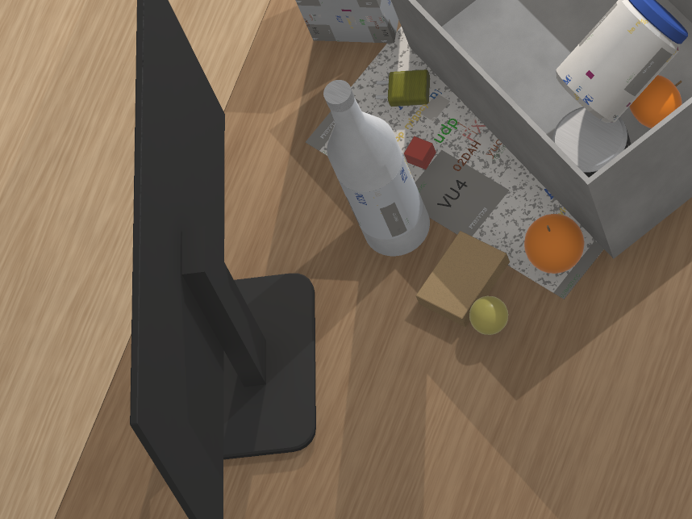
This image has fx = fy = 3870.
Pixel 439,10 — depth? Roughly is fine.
15 ft
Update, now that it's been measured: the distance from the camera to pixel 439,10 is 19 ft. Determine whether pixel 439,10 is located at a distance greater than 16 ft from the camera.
Yes
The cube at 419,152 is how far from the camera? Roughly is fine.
19 ft
